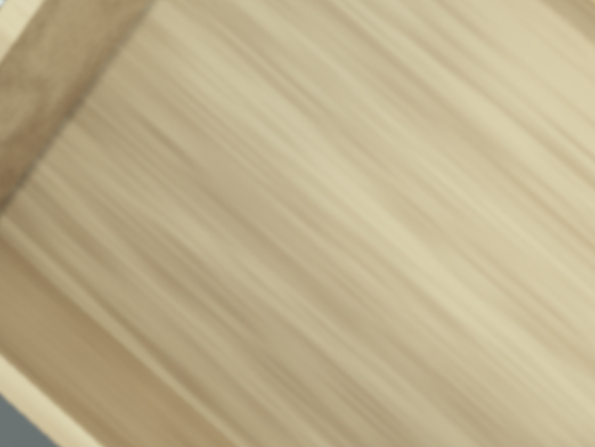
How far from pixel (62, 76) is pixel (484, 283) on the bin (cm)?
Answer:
Around 12.6 cm
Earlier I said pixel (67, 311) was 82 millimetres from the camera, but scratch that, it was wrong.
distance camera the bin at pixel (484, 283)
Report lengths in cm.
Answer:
Around 29.8 cm
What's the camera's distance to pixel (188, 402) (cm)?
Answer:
Around 32.8 cm
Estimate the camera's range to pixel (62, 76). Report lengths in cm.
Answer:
Around 31.2 cm
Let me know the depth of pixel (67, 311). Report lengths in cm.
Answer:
Around 32.8 cm
